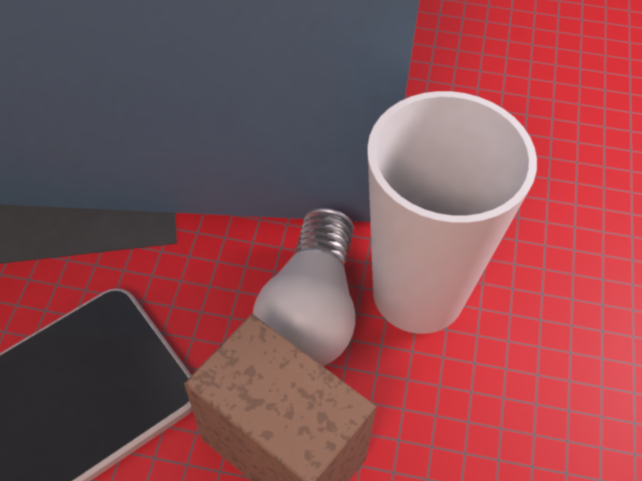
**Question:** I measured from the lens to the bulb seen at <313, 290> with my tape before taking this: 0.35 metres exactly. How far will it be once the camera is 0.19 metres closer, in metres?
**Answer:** That would be 0.16 metres.

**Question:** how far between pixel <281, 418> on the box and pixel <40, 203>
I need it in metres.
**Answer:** Straight line: 0.2 metres.

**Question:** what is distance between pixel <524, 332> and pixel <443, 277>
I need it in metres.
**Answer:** It comes to 0.08 metres.

